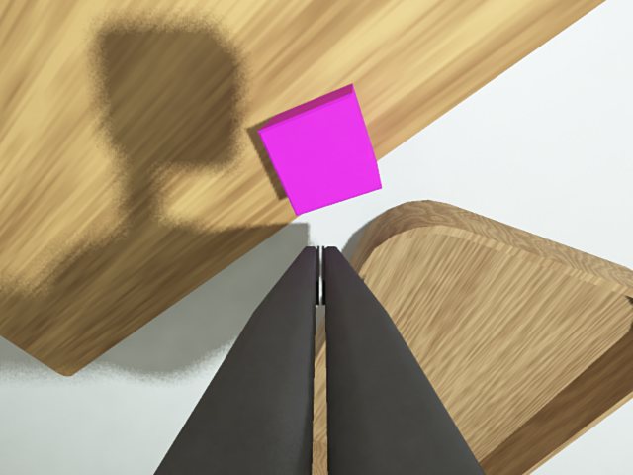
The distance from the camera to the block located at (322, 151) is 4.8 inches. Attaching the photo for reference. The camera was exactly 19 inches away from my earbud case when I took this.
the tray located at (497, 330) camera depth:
7.9 inches.
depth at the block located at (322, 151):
4.8 inches.
